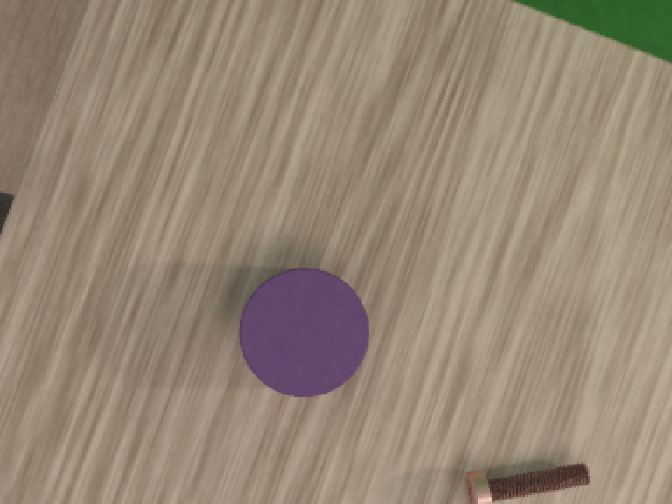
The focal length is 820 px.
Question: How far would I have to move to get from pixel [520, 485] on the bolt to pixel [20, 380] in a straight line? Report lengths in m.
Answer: 0.254 metres or so.

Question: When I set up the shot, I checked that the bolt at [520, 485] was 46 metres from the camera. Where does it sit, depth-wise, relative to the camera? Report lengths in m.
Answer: It looks closer to 0.401 metres, so I'd double-check that 46 metres.

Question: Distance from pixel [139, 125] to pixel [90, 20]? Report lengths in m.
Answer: roughly 0.057 metres

